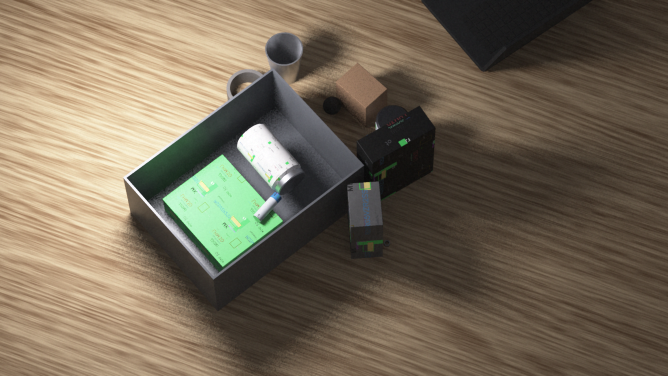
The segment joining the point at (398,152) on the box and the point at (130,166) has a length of 2 feet.
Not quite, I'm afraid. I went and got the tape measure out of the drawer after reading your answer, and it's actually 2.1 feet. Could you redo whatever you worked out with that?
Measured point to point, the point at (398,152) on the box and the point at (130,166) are 2.1 feet apart.
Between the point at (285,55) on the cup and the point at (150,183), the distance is 1.5 feet.
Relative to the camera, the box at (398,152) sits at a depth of 17 feet.
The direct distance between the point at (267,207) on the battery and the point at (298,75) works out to 1.3 feet.
